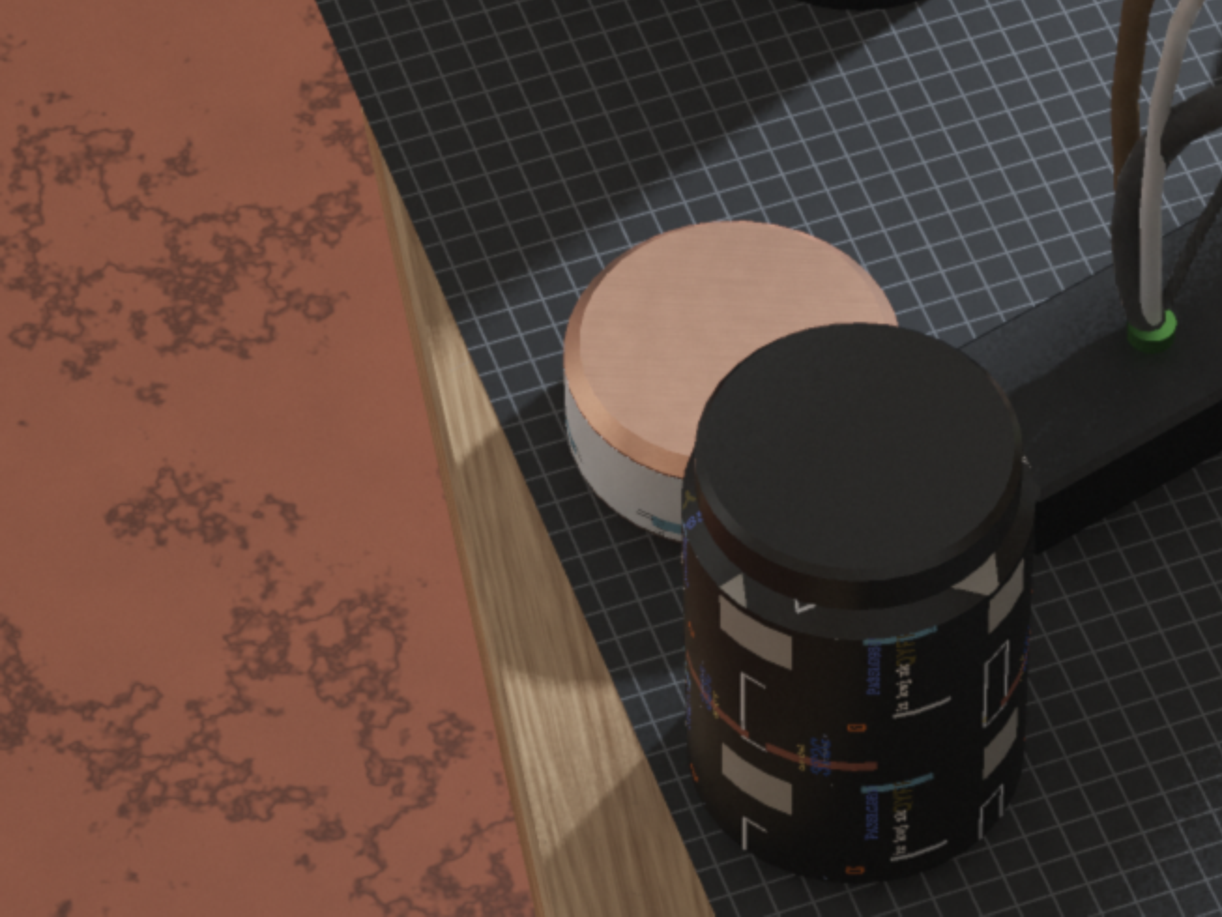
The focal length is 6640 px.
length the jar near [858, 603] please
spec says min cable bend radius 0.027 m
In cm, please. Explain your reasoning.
Depth ≈ 157.4 cm
Endpoints: (858, 322), (858, 882)
Span in pixels = 882 - 322 = 560 px
Physical span = depth × span in pixels / focal length = 157.4 × 560 / 6640 = 13.3 cm
